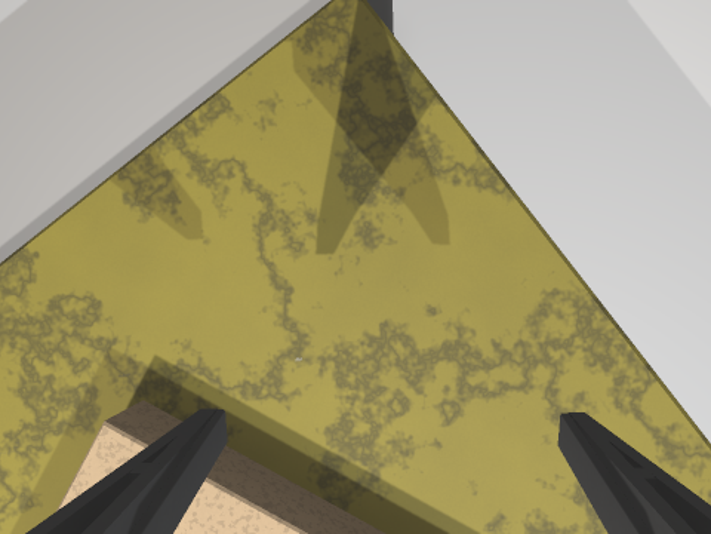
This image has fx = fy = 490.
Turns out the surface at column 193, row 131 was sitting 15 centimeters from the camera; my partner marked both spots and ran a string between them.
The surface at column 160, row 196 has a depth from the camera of 15.1 centimeters.
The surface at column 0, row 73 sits 82.8 centimeters from the camera.
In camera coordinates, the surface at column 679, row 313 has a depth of 72.7 centimeters.
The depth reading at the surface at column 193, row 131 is 15 centimeters.
